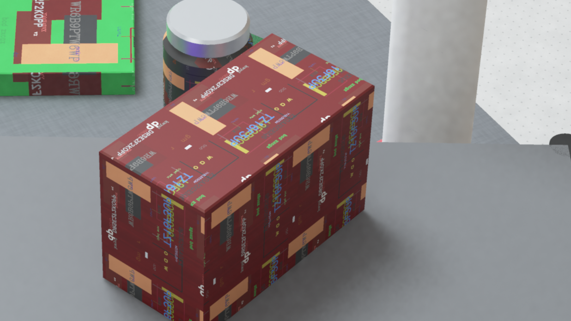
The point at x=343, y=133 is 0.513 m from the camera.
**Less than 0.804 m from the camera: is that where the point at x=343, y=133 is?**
Yes.

